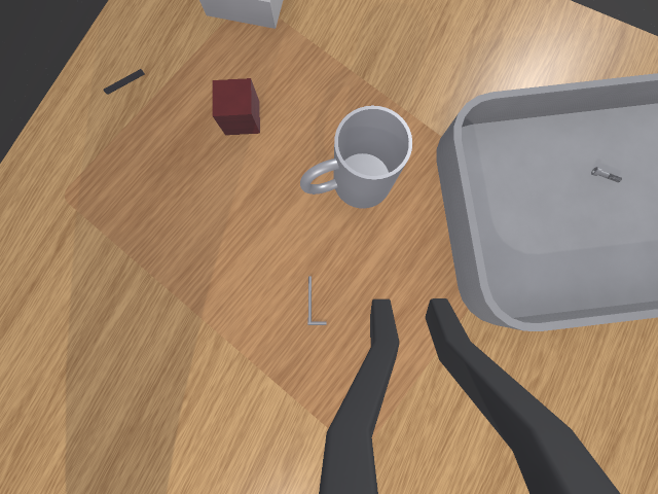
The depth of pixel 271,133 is 0.369 meters.
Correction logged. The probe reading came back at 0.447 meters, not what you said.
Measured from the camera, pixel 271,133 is 0.447 meters away.
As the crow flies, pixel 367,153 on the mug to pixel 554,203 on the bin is 0.258 meters.
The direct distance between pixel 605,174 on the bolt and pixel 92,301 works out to 0.695 meters.
